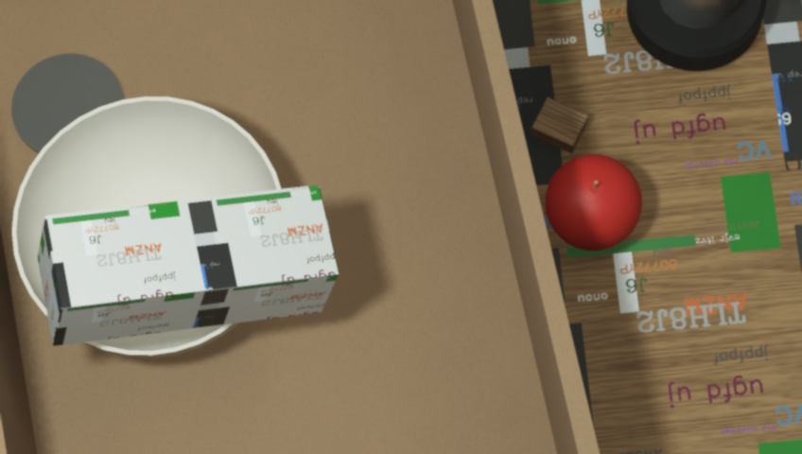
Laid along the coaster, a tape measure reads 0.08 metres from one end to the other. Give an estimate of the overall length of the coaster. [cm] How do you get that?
Actual span ≈ 8.0 cm (as stated)
There's nothing to calculate: the length is 8.0 cm.
